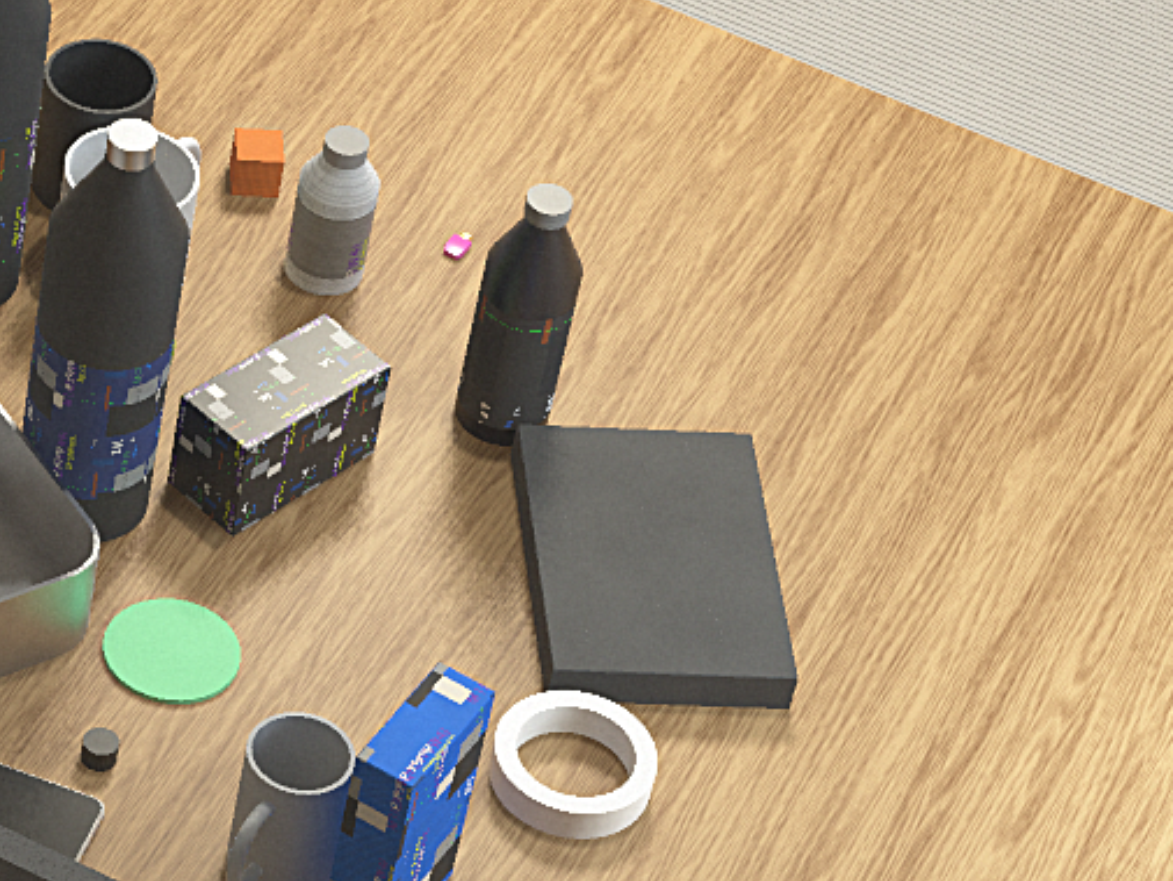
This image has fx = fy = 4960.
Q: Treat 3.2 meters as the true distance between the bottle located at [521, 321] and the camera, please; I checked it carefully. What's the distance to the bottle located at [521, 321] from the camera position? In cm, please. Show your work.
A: Depth = 320.0 cm (as stated)
There's nothing to calculate: the depth is 320.0 cm.
